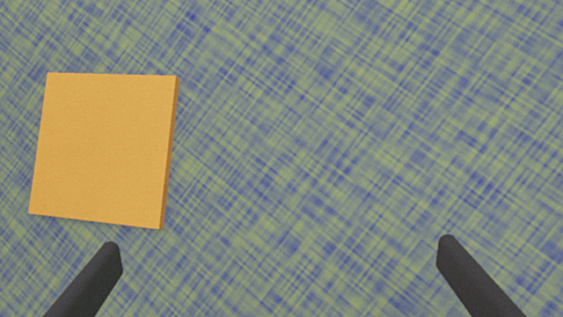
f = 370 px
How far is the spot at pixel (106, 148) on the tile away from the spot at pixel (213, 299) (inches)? 4
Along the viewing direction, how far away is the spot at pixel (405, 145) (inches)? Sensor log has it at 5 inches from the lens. 5
